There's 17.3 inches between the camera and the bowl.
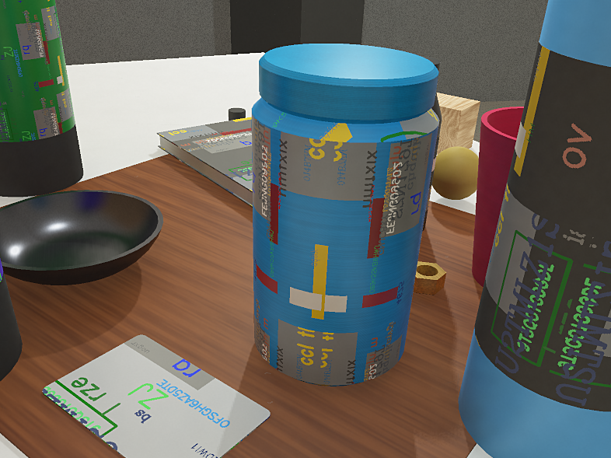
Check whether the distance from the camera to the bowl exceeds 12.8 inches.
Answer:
Yes
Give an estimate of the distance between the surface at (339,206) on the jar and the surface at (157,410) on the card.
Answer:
It comes to 5.4 inches.
